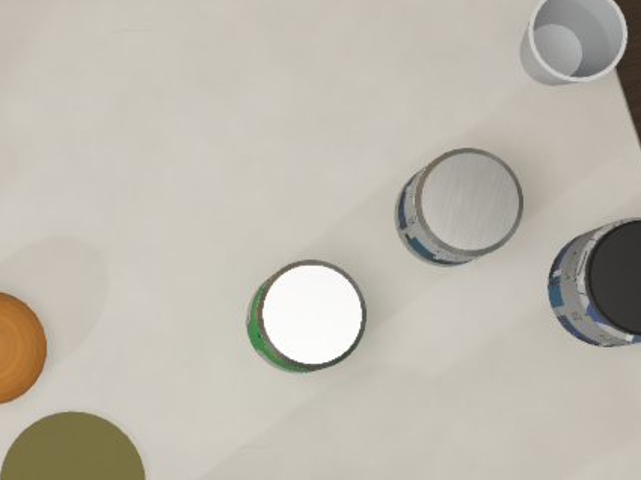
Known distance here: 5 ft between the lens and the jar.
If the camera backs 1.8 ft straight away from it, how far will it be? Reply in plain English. Going by the figure you gave, it's 6.8 ft.
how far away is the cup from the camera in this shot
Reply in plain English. 5.5 ft from the camera.
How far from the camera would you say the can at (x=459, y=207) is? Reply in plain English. Depth: 5.1 ft.
